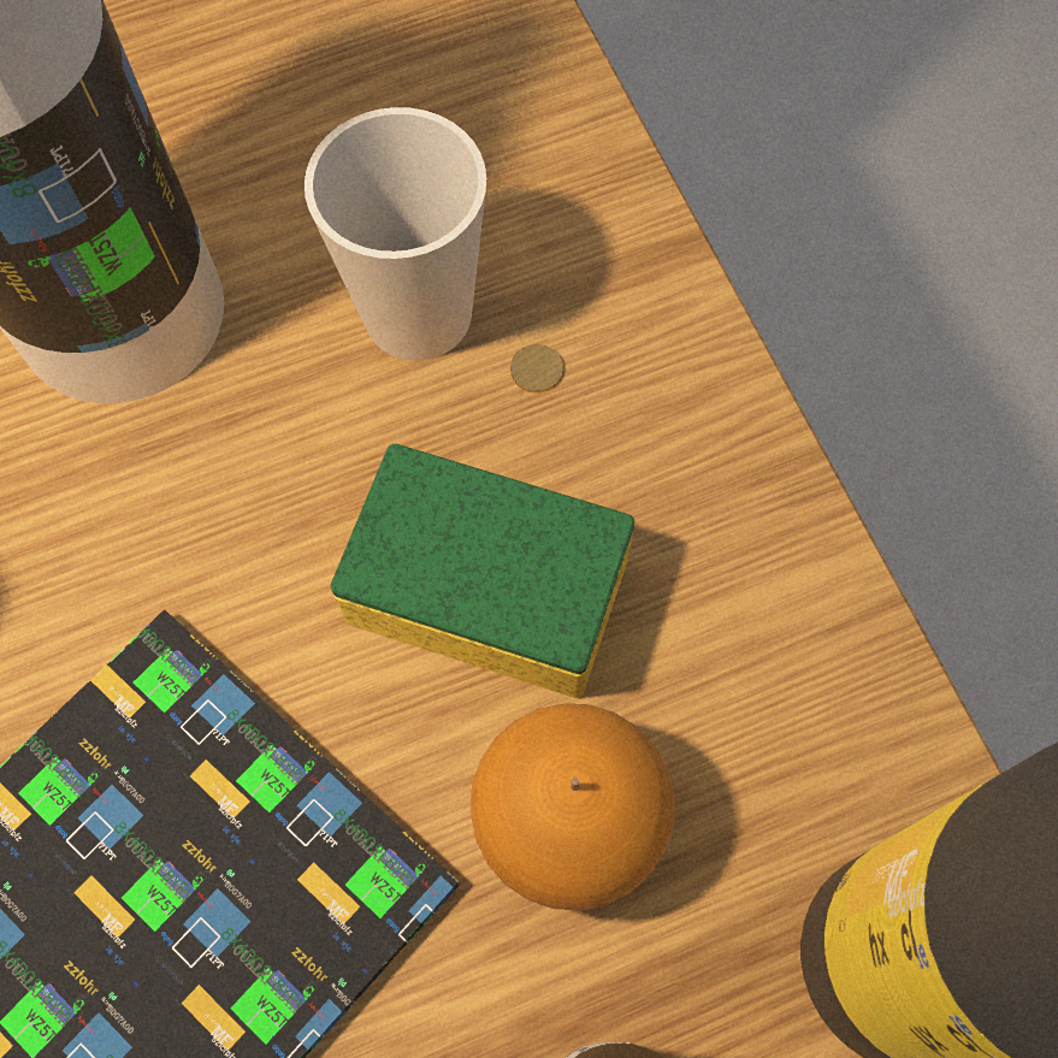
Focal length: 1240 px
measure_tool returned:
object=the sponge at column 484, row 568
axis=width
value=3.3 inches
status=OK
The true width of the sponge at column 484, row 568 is 3.3 inches.
